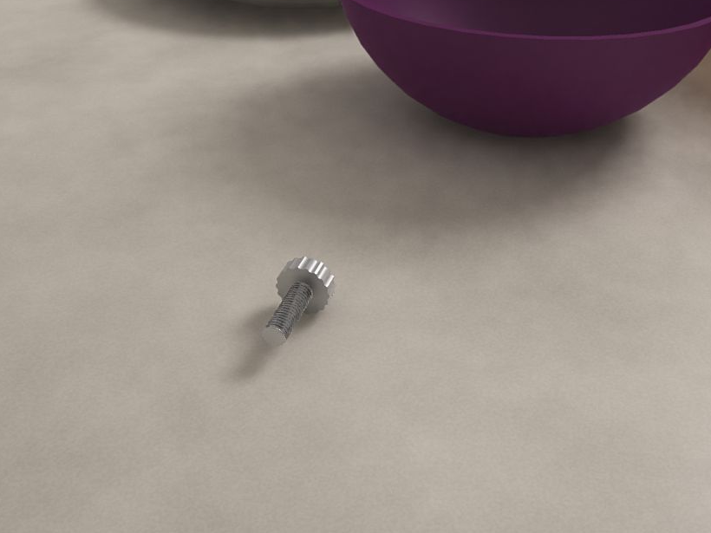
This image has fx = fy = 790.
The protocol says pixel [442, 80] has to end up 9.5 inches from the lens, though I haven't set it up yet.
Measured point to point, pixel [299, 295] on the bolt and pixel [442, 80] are 3.9 inches apart.
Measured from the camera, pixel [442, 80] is 10 inches away.
